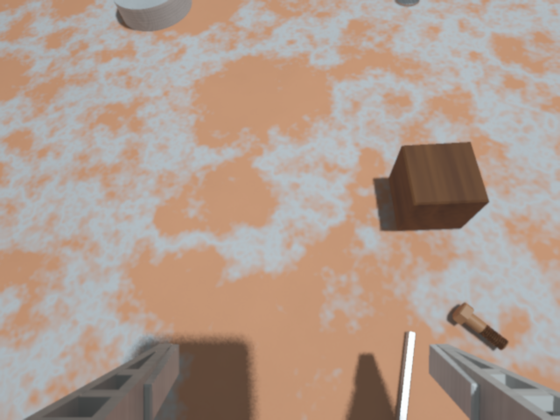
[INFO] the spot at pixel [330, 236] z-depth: 18.5 centimeters
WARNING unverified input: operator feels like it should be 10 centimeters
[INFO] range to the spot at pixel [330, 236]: 18.5 centimeters
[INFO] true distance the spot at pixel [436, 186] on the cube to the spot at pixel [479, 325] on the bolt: 6.7 centimeters
